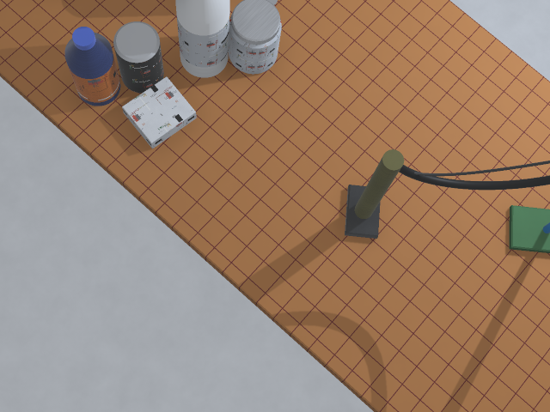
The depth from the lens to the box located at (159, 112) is 1.39m.
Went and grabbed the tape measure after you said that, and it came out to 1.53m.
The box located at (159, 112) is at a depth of 1.53m.
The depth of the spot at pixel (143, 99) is 1.53m.
